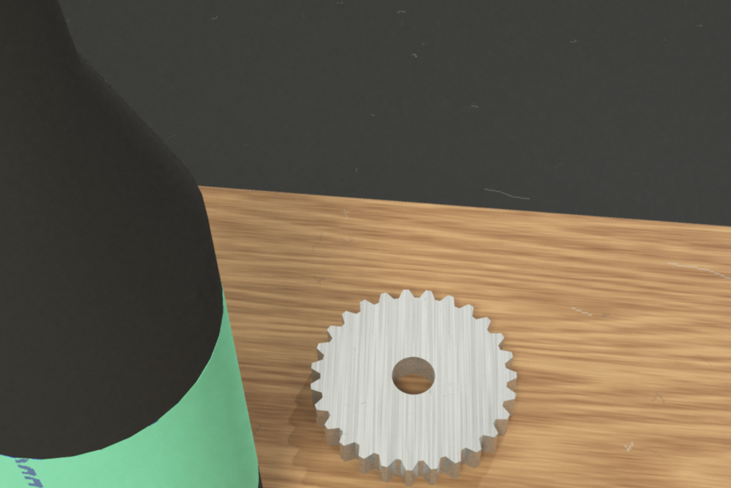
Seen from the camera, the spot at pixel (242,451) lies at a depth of 0.265 m.
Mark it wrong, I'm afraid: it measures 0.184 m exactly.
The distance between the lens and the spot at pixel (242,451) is 0.184 m.
